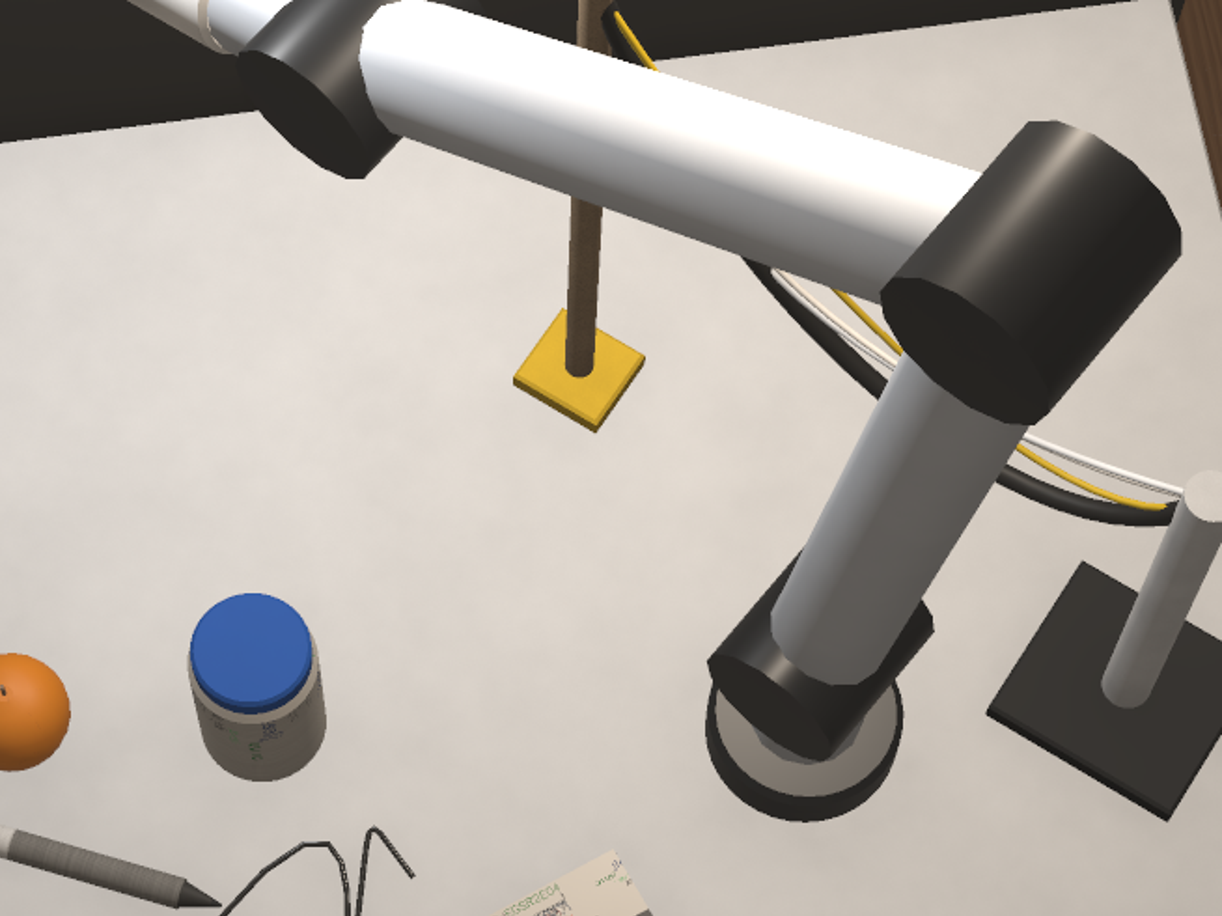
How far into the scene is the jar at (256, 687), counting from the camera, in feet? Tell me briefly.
Measured from the camera, the jar at (256, 687) is 6.1 ft away.
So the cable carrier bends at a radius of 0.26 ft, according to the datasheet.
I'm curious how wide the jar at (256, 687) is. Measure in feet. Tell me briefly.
The width of the jar at (256, 687) is 0.2 ft.
